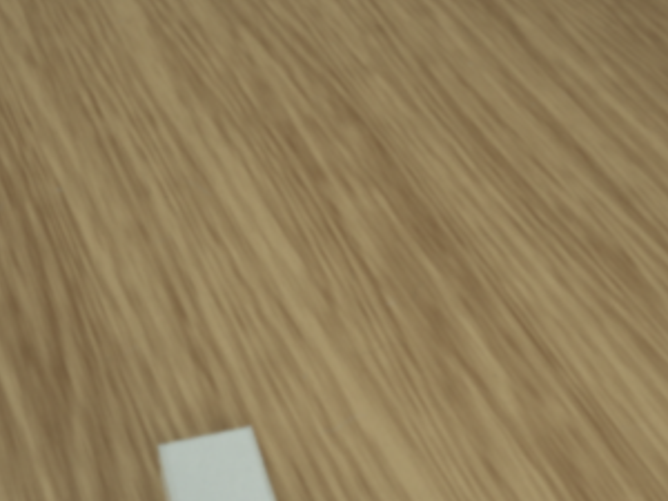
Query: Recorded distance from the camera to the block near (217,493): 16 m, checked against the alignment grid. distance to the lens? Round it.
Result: About 16 cm, going by the photo. Is 16 m a typo?
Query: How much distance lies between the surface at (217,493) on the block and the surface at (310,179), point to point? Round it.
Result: 12 cm
